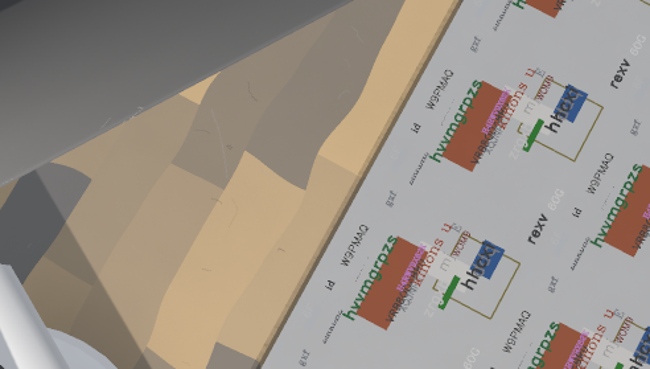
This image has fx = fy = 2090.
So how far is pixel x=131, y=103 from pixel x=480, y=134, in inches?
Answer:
It's about 63.3 inches.
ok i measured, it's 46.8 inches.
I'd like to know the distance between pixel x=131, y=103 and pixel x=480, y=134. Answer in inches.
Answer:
From what you told me, 46.8 inches.
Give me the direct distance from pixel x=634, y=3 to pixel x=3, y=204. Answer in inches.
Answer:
Straight line: 32.1 inches.
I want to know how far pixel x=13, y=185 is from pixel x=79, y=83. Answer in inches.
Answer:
I get 19.2 inches.
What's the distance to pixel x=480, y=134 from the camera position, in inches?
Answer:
57.3 inches from the camera.
